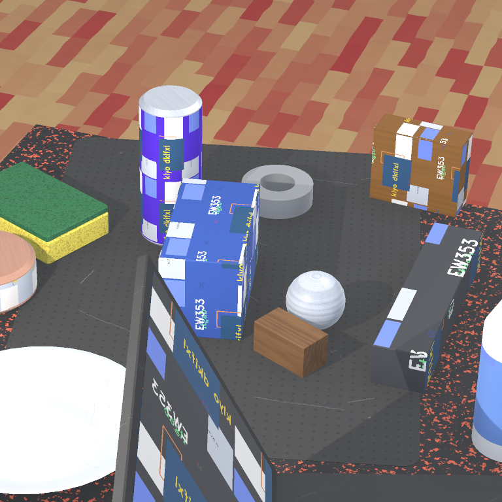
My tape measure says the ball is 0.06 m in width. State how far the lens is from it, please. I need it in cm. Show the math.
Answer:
Actual span = 6.0 cm (from the question)
Edges: (291, 283), (343, 312)
Apparent span = √((343 − 291)² + (312 − 283)²) = 60 px
Focal length ≈ 1800 px
Depth = focal length × actual span ÷ apparent span = 1800 × 6.0 ÷ 60 = 180.0 cm
